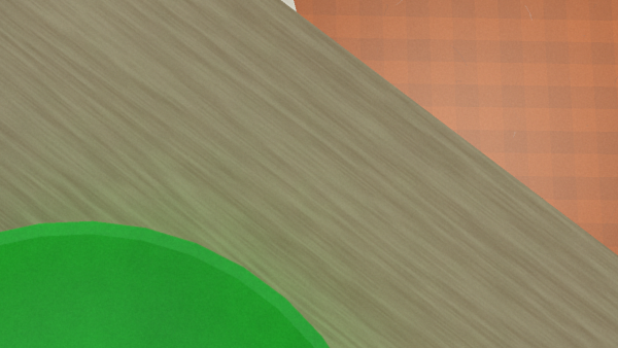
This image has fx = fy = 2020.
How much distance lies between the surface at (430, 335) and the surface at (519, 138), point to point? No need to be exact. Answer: 57 cm
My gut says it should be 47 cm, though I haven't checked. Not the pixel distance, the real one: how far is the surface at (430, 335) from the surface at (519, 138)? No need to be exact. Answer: 57 cm
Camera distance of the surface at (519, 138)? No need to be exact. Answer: 104 cm
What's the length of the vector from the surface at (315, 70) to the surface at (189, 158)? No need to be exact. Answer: 4 cm
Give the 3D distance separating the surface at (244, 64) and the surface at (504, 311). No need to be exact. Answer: 9 cm
